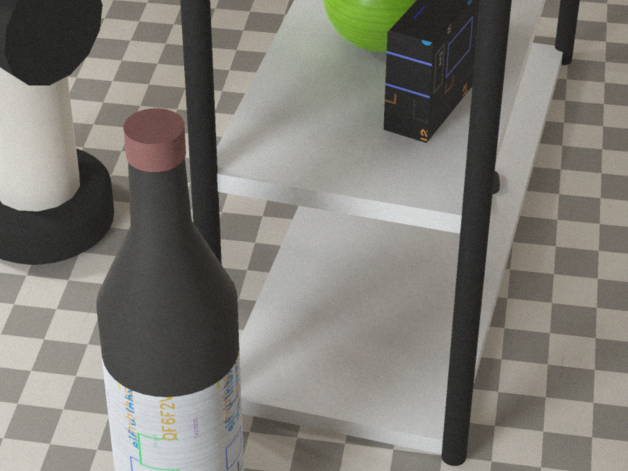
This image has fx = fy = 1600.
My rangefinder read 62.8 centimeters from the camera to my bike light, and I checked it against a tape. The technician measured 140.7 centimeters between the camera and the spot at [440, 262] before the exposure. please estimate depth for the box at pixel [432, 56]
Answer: 111.4 centimeters
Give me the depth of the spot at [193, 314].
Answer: 101.6 centimeters
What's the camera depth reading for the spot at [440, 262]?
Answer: 140.7 centimeters
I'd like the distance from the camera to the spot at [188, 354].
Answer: 102.4 centimeters
